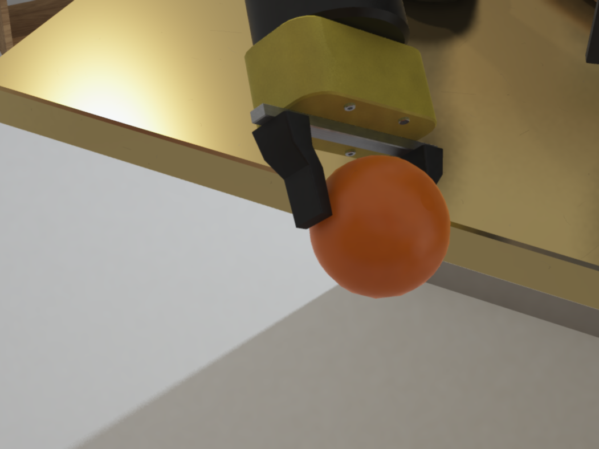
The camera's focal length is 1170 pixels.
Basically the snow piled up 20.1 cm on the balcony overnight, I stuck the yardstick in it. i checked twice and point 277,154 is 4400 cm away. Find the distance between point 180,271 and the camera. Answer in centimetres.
I'd estimate 191.2 cm.
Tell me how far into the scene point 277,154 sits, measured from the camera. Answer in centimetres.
Roughly 47.8 cm. The 4400 cm figure must have the wrong number or unit.
